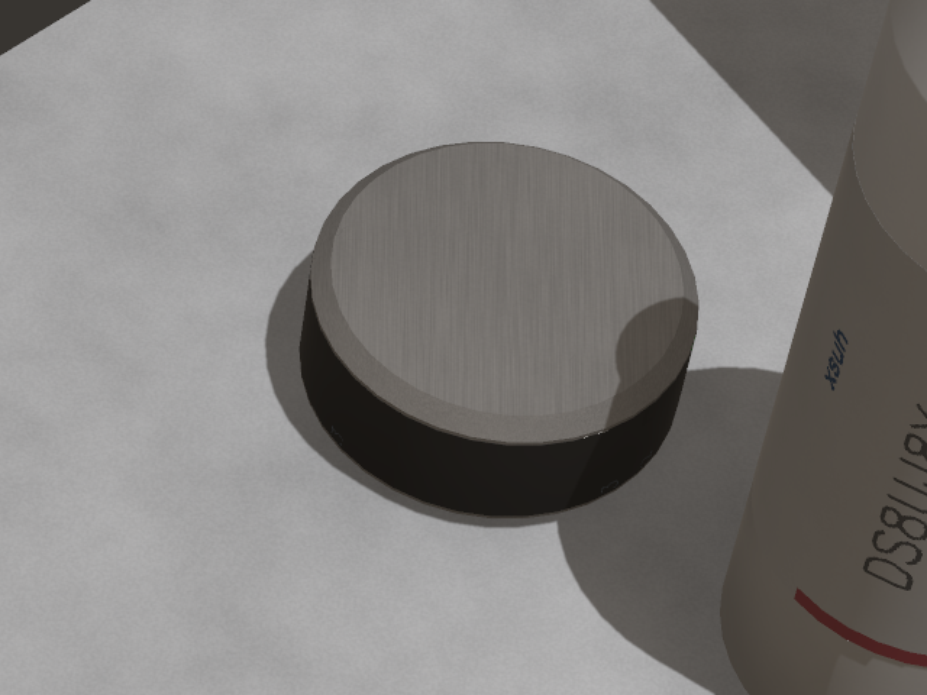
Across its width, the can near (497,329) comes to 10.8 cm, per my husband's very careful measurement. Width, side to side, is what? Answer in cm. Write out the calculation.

Actual size ≈ 10.8 cm (your figure)
There's nothing to calculate: the width is 10.8 cm.
